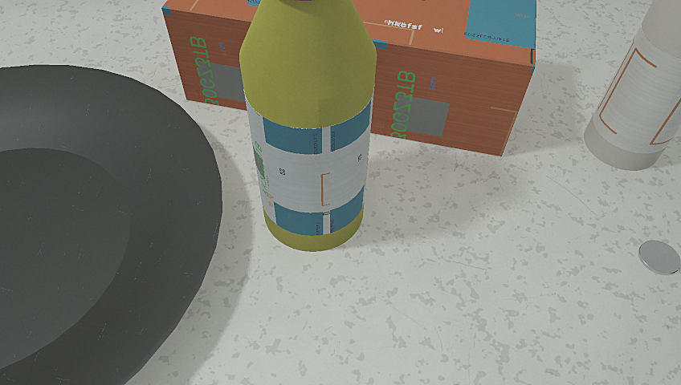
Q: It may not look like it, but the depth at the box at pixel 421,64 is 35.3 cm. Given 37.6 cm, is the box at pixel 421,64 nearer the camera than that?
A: yes
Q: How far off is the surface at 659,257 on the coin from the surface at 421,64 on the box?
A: It comes to 19.7 cm.
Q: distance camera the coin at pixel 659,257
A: 34.6 cm from the camera.
